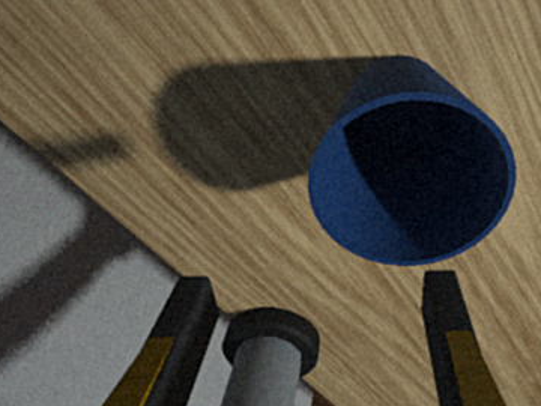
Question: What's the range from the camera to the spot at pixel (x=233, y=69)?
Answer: ~25 cm.

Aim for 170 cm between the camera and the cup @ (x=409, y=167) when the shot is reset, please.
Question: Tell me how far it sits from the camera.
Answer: ~23.2 cm.

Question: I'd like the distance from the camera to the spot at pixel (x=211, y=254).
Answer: ~34.7 cm.

